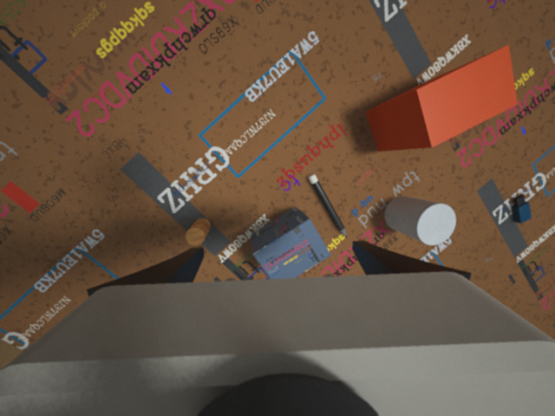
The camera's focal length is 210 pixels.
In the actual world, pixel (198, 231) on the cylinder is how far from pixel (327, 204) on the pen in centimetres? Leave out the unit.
14.5
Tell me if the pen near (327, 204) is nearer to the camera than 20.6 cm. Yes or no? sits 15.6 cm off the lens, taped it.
yes
